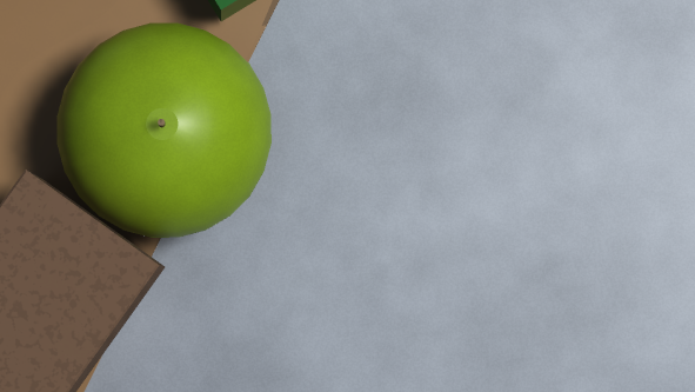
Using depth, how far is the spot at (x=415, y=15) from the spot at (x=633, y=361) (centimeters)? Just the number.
16
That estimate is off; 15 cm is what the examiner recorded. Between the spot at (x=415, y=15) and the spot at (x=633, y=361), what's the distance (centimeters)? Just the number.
15
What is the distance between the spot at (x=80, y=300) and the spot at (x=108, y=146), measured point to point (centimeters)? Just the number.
5.6
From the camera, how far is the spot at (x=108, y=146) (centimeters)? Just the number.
81.5
